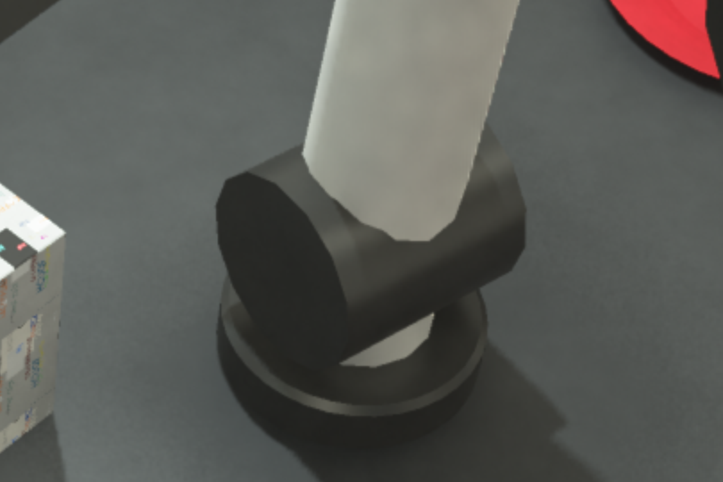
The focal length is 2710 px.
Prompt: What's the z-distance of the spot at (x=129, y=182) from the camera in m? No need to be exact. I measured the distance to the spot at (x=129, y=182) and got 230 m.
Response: I think there's been a mix-up: it looks like 1.5 m, not 230 m.

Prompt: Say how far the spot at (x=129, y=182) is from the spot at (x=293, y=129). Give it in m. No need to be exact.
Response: The distance is about 0.1 m.

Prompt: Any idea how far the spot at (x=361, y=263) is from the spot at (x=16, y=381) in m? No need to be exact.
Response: Roughly 0.2 m in a straight line.

